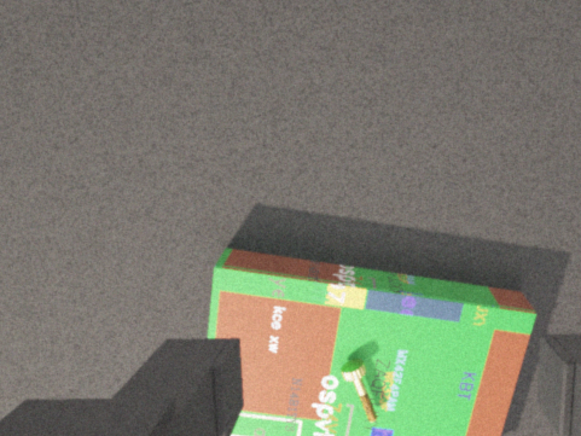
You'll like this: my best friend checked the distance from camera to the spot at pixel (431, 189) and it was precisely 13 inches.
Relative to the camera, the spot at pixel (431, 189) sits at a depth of 13 inches.
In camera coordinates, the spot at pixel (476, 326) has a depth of 12.6 inches.
